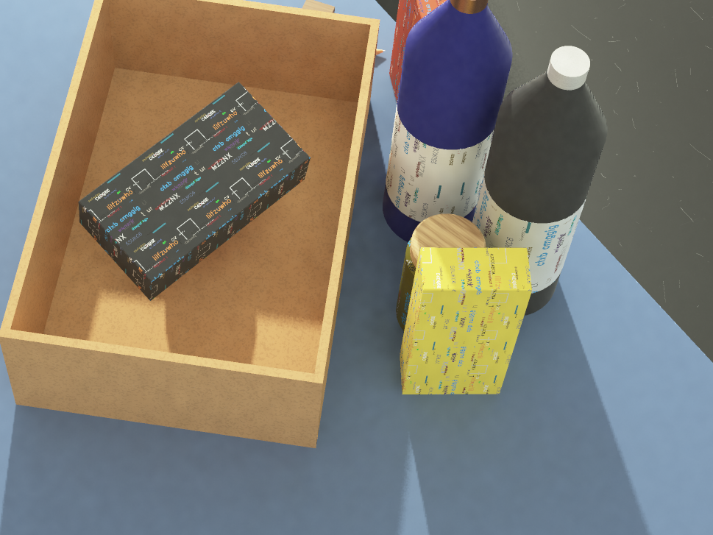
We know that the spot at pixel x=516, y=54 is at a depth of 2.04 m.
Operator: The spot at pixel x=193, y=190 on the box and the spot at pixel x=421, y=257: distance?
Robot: Approx. 0.16 m
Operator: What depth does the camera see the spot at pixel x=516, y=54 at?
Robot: 2.04 m
